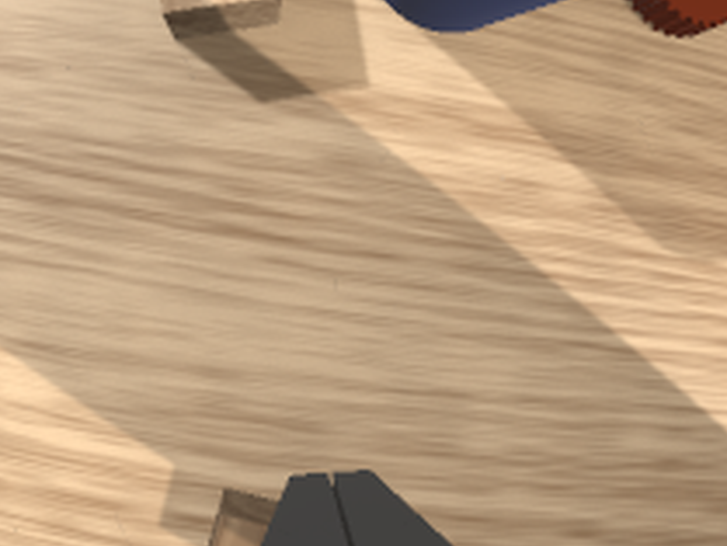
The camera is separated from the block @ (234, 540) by 22.1 cm.
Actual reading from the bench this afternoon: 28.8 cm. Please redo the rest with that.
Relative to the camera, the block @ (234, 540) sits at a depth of 28.8 cm.
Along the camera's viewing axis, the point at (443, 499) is 33.5 cm out.
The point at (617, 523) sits 35 cm from the camera.
